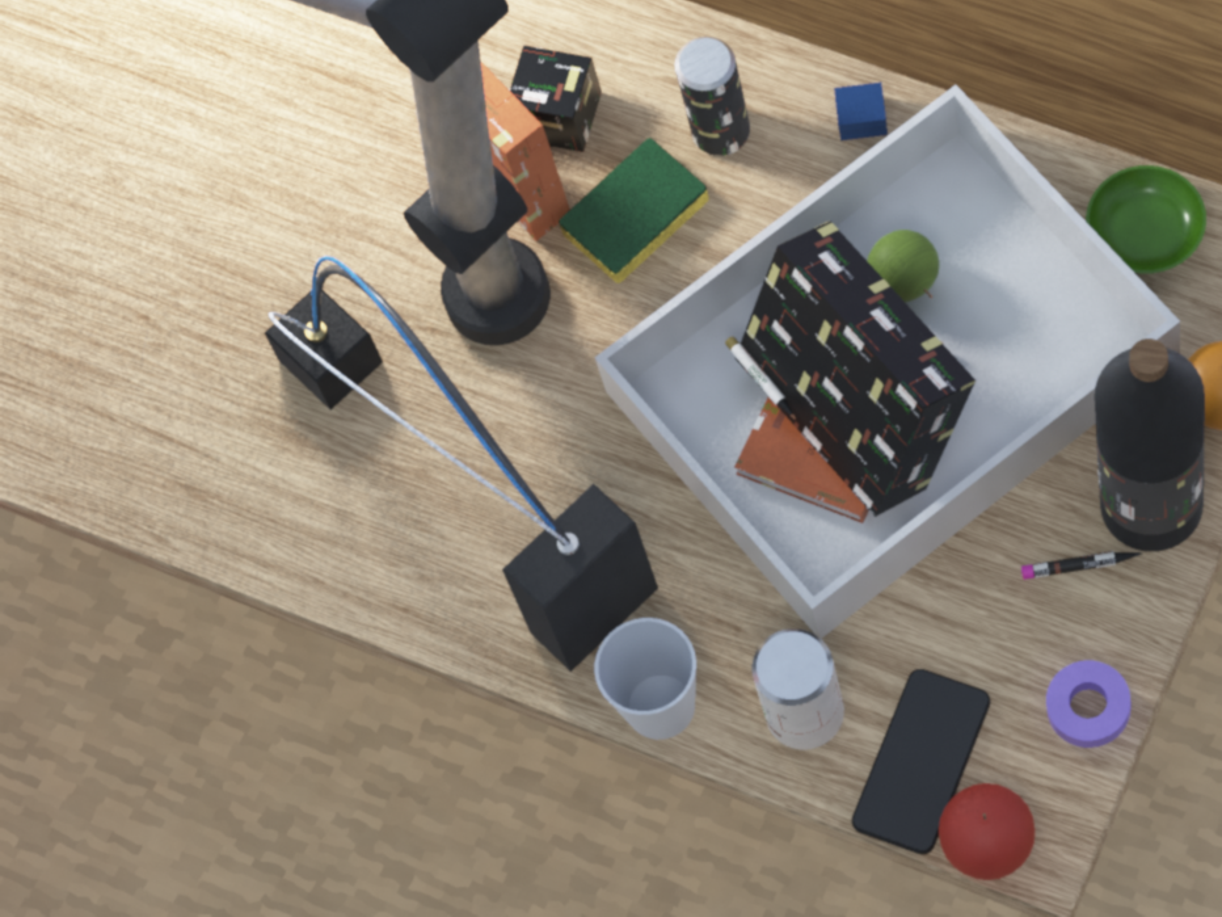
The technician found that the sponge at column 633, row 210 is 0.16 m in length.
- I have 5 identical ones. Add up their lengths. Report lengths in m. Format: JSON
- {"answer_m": 0.8}
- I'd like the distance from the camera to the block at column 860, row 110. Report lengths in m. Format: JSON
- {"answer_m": 4.67}
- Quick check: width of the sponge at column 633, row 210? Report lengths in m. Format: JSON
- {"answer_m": 0.11}
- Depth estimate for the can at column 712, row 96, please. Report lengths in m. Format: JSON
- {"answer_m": 4.56}
